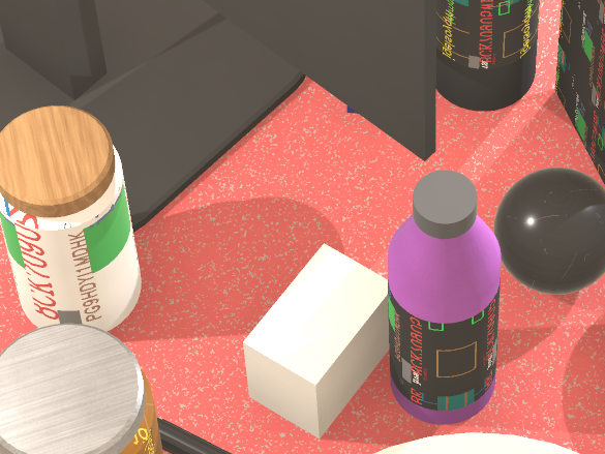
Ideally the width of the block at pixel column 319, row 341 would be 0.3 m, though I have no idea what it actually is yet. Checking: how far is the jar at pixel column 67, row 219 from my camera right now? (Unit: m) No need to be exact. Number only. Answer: 1.2
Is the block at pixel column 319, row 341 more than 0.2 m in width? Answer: No.
